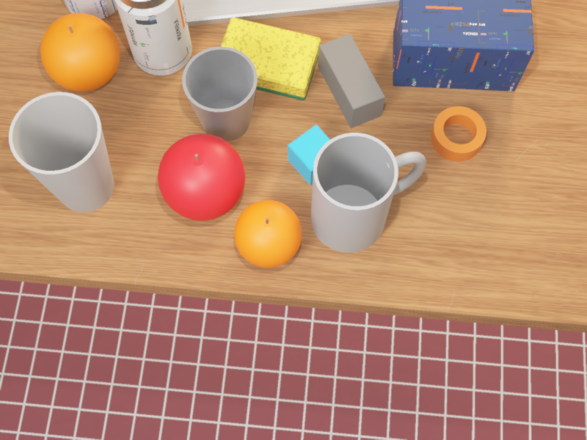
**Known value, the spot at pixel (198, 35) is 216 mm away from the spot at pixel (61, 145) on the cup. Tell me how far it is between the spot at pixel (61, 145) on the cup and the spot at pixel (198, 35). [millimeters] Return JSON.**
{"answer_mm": 216}

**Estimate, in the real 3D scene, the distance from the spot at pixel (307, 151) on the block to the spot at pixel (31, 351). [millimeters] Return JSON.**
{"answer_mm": 1139}

